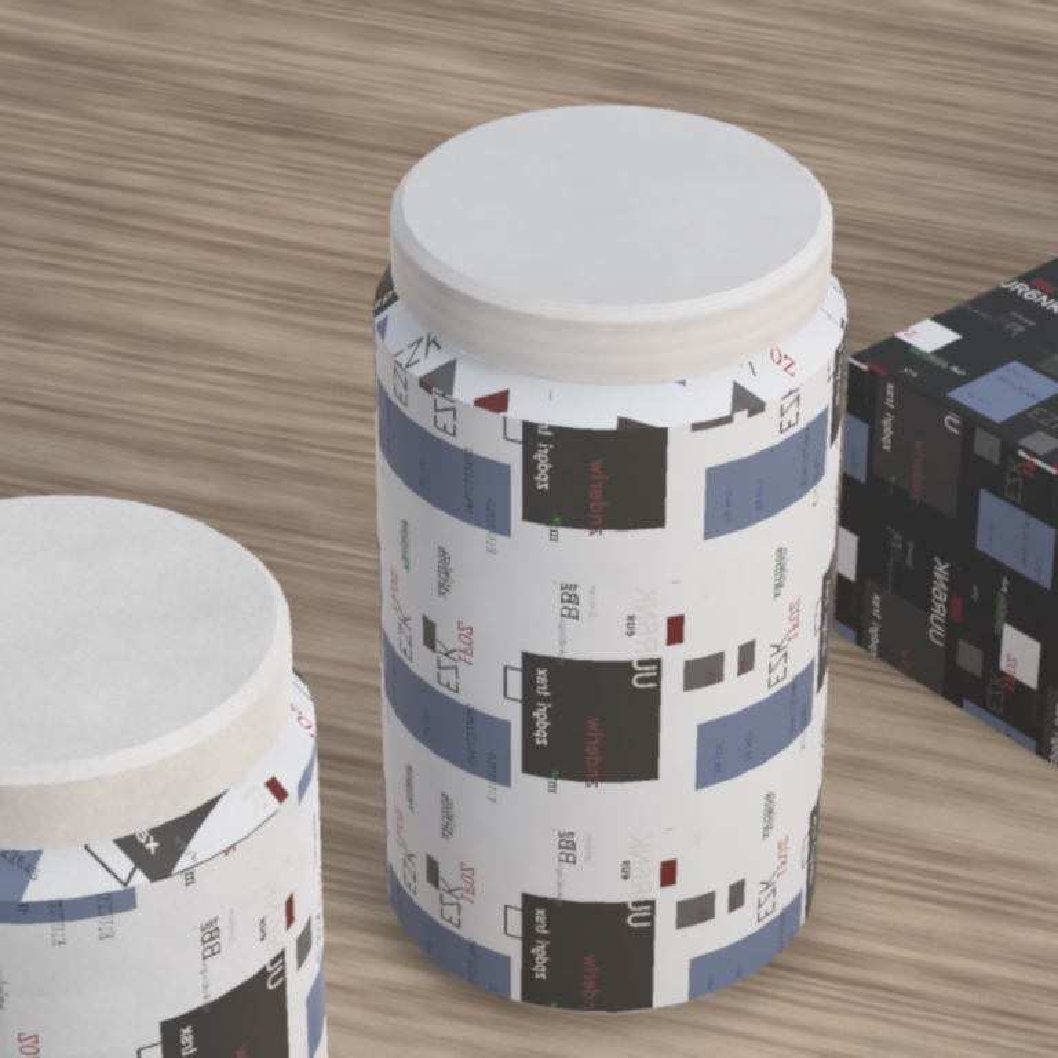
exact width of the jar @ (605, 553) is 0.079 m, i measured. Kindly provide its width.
0.079 m wide.
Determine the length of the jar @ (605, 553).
0.162 m.
